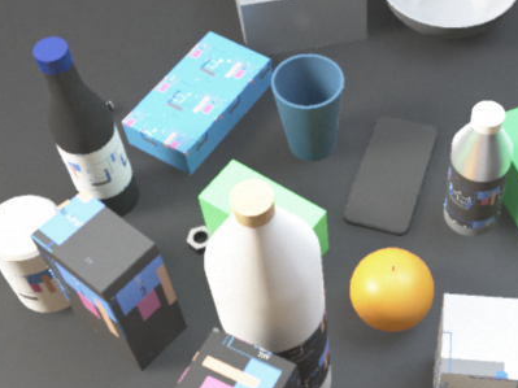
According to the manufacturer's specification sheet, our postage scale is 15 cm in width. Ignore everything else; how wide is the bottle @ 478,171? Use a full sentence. For the bottle @ 478,171, the width is 5.5 cm.
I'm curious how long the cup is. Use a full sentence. The span of the cup along its longest direction is 11.7 cm.
